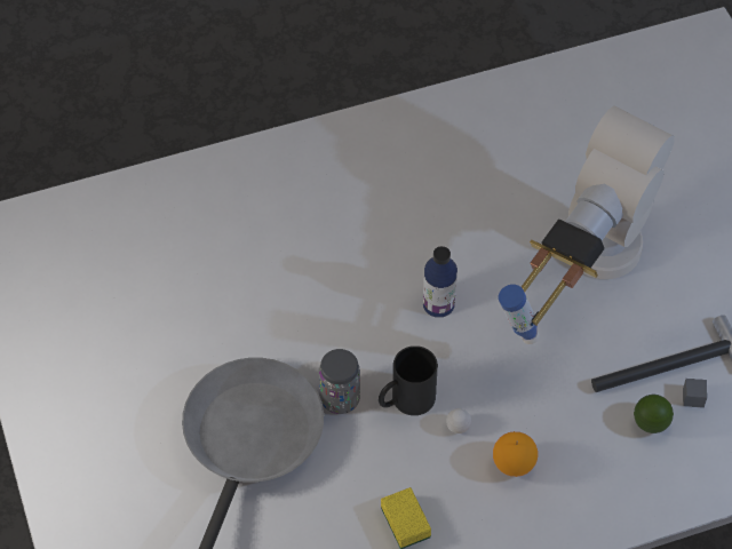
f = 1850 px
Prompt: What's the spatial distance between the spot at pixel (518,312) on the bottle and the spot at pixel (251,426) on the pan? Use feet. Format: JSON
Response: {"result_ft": 1.7}

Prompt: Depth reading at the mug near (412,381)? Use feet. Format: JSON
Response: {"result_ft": 10.5}

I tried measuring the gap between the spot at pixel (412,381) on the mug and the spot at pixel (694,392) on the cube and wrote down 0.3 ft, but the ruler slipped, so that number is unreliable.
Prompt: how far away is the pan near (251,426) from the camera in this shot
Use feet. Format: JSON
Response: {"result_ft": 10.4}

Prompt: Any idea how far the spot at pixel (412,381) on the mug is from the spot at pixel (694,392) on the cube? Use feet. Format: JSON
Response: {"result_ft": 1.6}

